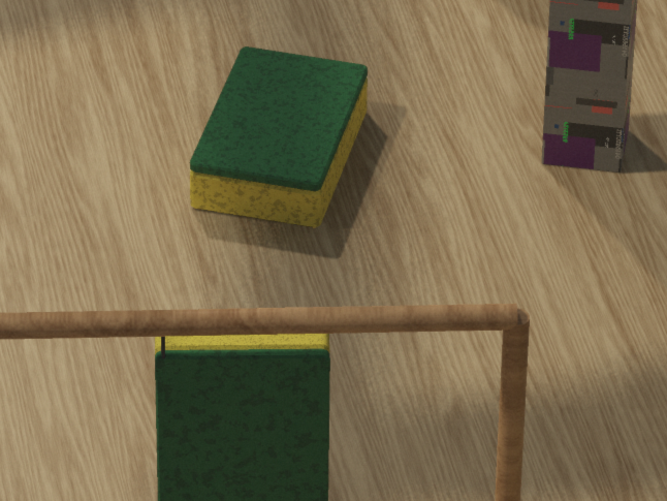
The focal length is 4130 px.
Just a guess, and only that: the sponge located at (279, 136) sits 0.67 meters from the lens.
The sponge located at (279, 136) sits 2.14 meters from the camera.
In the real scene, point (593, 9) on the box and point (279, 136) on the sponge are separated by 0.18 meters, point to point.
